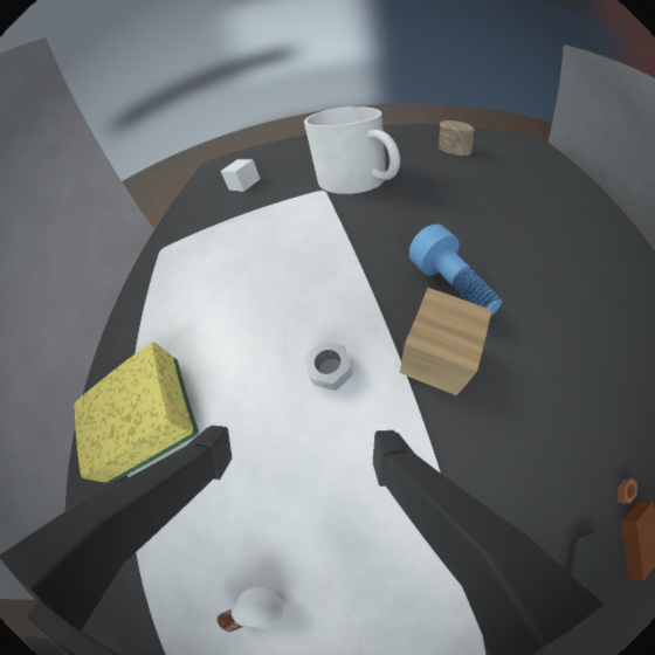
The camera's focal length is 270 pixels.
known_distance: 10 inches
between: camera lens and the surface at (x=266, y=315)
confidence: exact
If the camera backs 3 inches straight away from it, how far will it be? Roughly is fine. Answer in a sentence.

That would be 13 inches.

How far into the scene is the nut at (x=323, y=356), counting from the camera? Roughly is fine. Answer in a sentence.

The distance between the lens and the nut at (x=323, y=356) is 8 inches.

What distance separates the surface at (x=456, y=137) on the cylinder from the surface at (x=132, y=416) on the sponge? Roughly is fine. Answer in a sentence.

As the crow flies, the surface at (x=456, y=137) on the cylinder to the surface at (x=132, y=416) on the sponge is 23 inches.

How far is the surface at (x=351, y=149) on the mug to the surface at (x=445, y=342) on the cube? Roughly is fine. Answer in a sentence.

As the crow flies, the surface at (x=351, y=149) on the mug to the surface at (x=445, y=342) on the cube is 11 inches.

